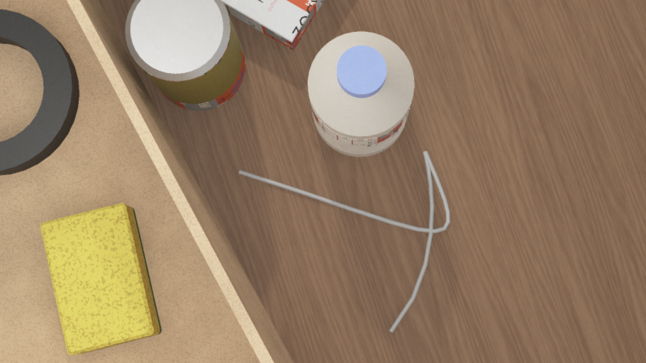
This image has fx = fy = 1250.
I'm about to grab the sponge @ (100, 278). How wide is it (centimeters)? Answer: The sponge @ (100, 278) measures 6.3 centimetres across.
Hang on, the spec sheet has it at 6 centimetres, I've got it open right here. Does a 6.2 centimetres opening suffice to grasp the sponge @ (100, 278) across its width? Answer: yep
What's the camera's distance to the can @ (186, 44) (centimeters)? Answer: The z-distance from the camera to the can @ (186, 44) is 74.1 centimetres.
